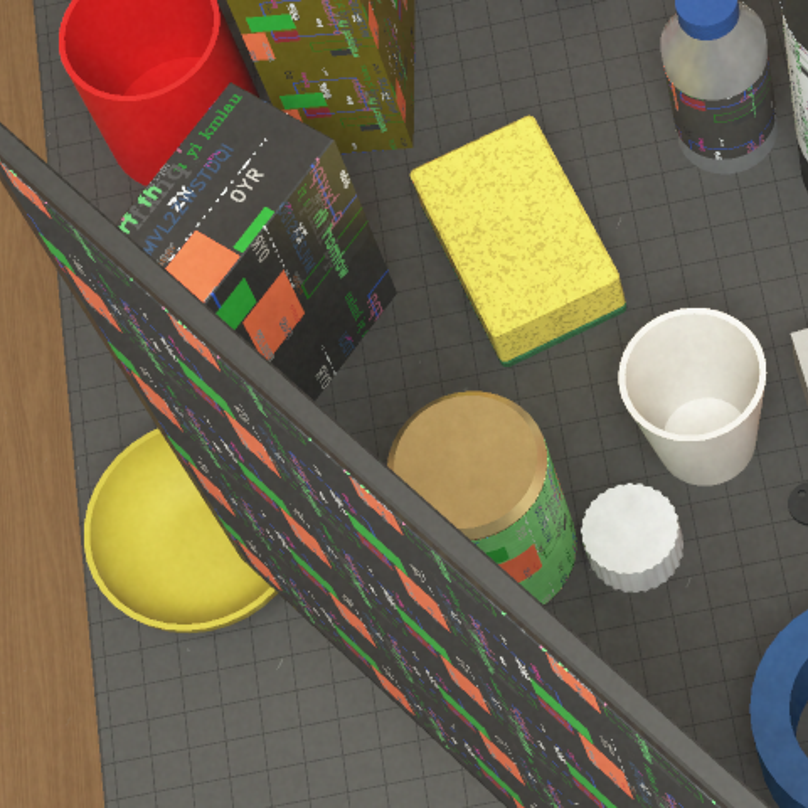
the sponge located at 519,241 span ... 0.4 ft
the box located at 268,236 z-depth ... 4.3 ft
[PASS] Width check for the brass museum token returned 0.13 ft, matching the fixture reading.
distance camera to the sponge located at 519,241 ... 4.6 ft
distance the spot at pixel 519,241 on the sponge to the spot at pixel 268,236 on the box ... 0.5 ft
